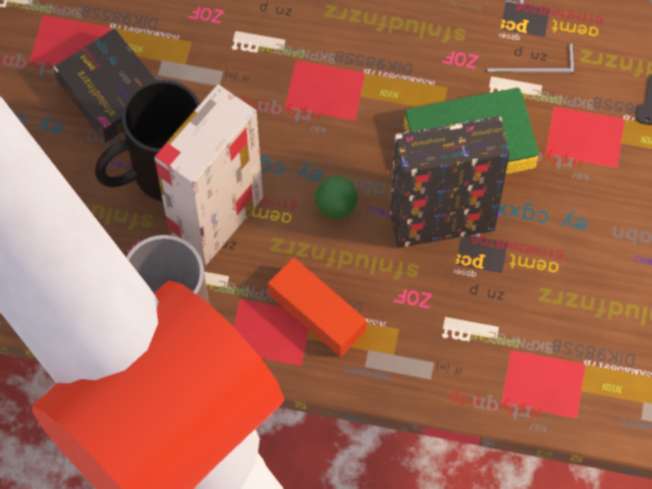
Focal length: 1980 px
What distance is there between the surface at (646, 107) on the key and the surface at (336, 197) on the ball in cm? Approximately 31 cm.
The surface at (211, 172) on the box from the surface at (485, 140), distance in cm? Approximately 23 cm.
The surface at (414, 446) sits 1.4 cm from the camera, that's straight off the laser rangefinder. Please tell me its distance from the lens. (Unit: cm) Roughly 270 cm. The 1.4 cm figure must have the wrong number or unit.
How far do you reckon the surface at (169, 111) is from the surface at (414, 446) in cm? Approximately 100 cm.
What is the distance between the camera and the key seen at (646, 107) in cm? Approximately 187 cm.
